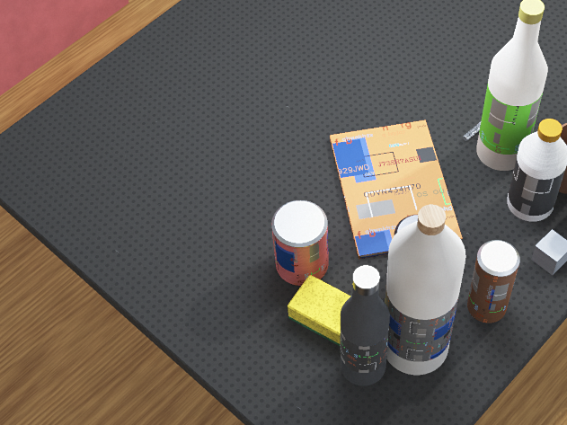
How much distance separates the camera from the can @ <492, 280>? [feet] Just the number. 4.2
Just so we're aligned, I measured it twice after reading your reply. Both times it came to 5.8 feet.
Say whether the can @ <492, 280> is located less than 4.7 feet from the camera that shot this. No.
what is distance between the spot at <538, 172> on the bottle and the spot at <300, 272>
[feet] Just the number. 1.6
